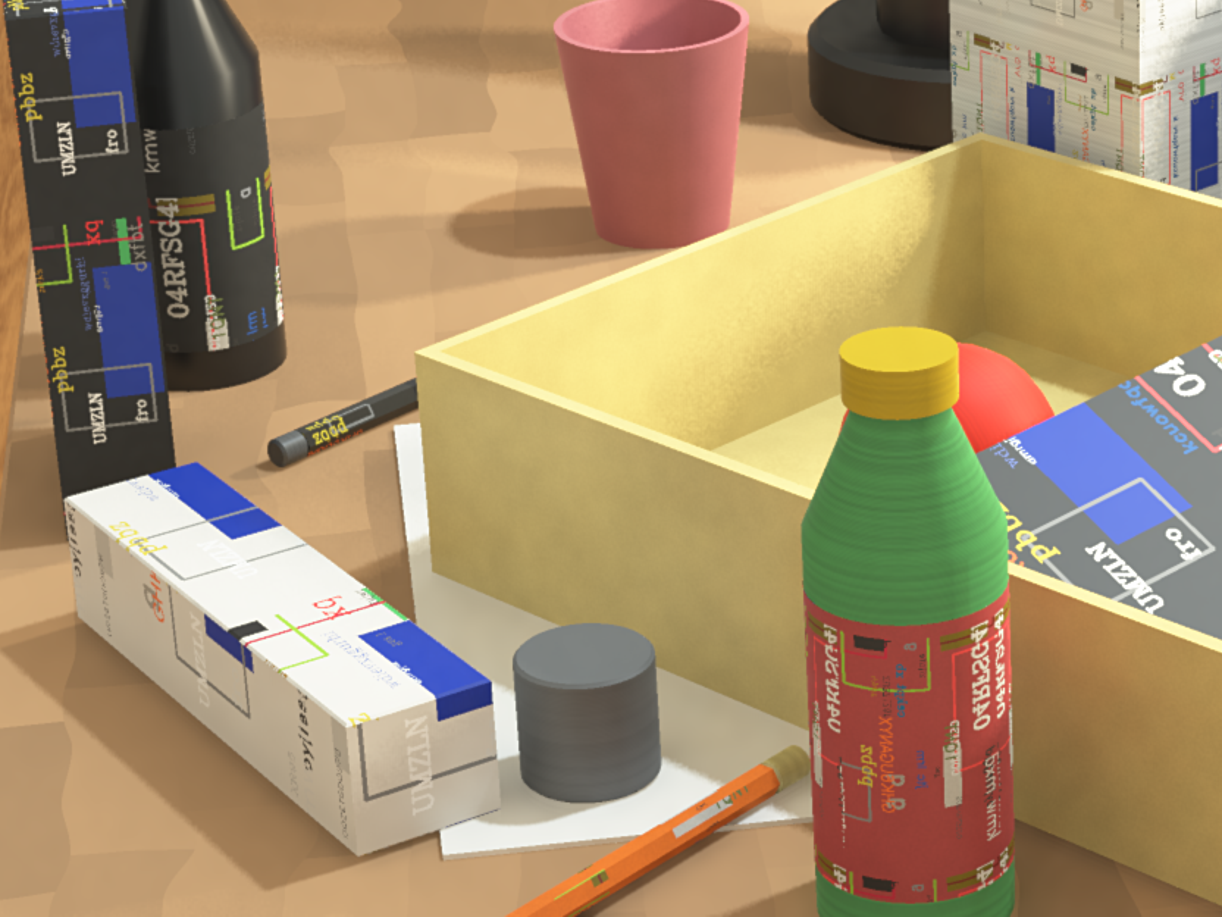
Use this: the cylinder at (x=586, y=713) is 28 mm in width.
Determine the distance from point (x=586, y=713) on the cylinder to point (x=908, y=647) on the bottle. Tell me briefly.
I get 98 mm.
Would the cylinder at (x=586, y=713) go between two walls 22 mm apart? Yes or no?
No.
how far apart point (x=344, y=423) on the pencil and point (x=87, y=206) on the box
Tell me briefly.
It comes to 103 mm.
